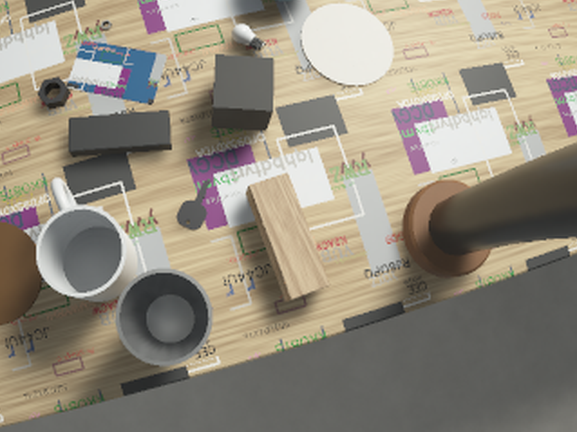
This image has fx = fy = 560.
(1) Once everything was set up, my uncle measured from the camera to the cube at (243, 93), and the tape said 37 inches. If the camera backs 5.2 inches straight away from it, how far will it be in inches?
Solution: 42.2 inches
